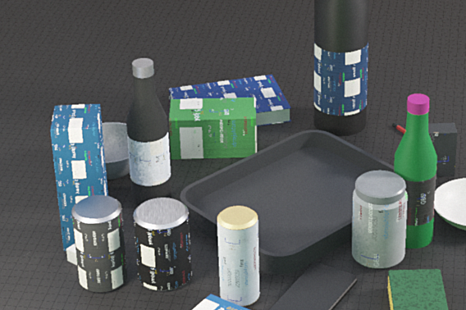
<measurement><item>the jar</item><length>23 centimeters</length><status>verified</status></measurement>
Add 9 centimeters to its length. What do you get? 32 centimeters
